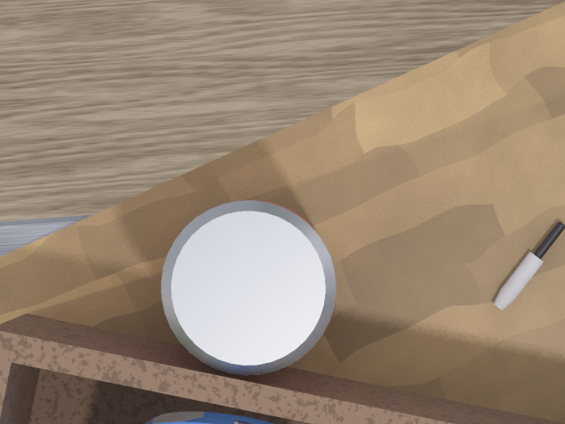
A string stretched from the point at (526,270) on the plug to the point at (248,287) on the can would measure 163 mm.
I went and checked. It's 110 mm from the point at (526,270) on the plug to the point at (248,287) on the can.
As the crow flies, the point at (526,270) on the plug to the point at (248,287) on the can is 110 mm.
